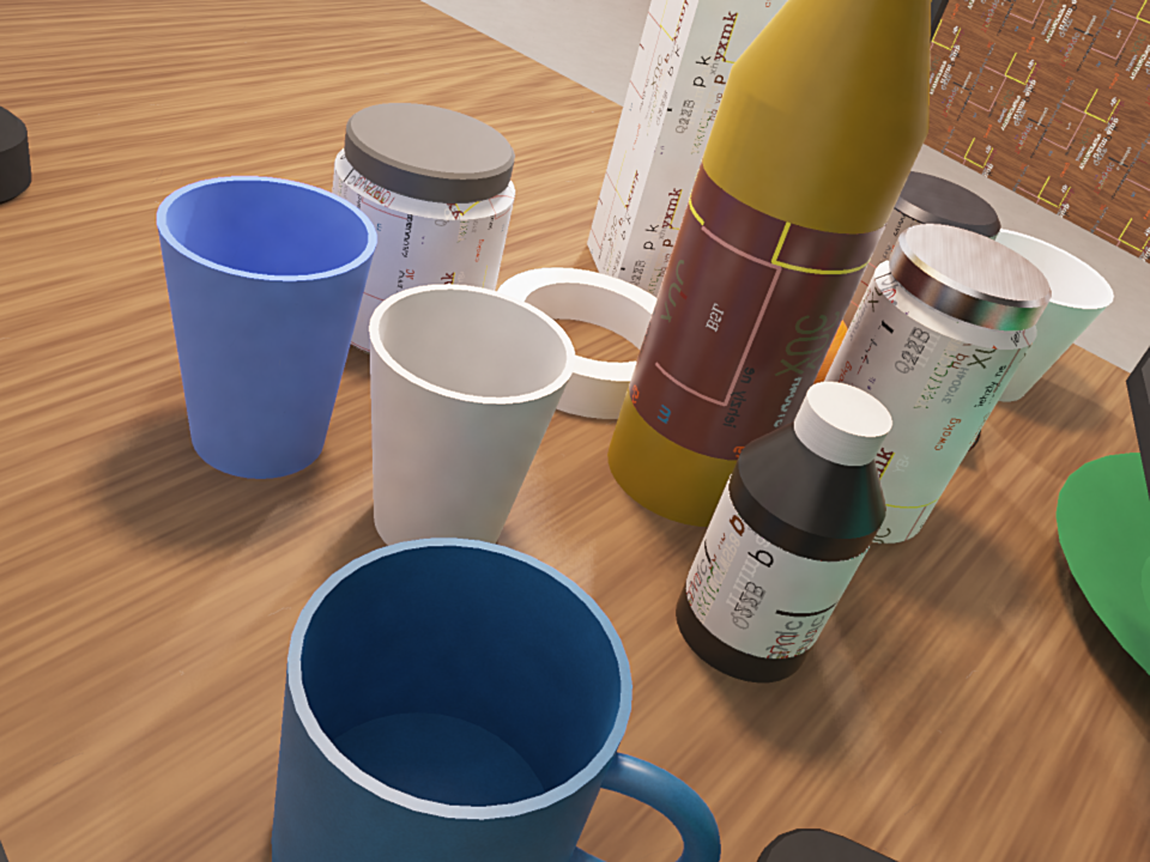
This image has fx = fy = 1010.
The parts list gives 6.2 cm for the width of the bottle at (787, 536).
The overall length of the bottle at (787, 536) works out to 14.2 cm.
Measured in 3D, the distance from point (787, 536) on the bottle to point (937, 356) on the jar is 13.6 cm.
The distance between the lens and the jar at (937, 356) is 47.8 cm.
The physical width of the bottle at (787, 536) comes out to 6.2 cm.
